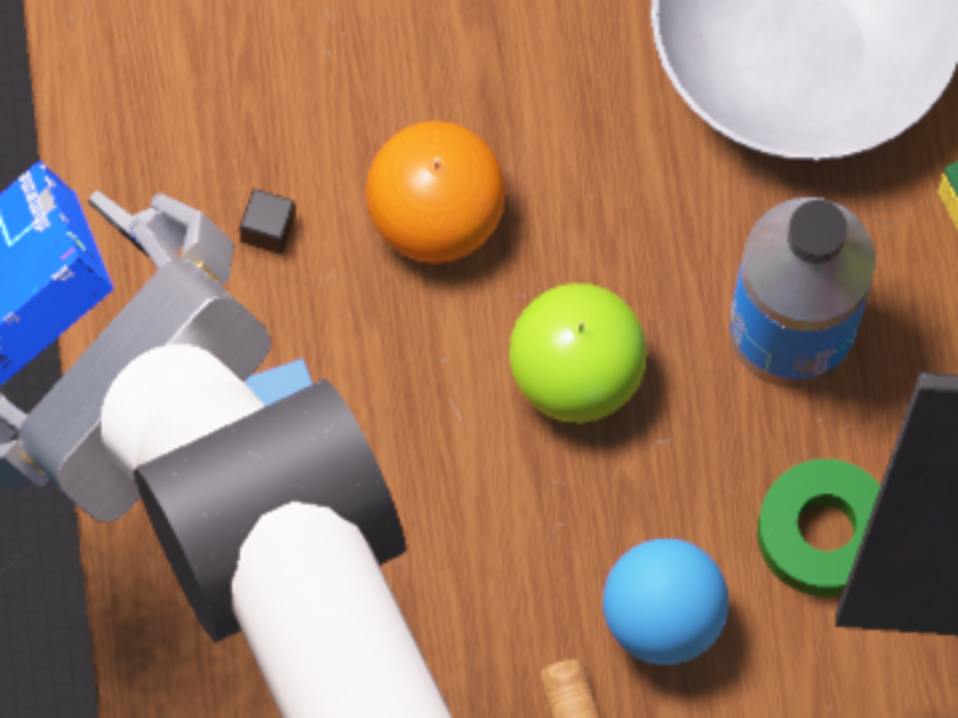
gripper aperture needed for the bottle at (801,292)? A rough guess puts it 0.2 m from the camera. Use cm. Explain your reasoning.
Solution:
Distance from the camera ≈ 234.6 cm
Edge pixels: (740, 275), (861, 309)
Span in the image = √((861 - 740)² + (309 - 275)²) = 126 px
Focal length ≈ 4500 px
True span = distance from the camera · span in the image / focal length = 234.6 · 126 / 4500 = 6.6 cm
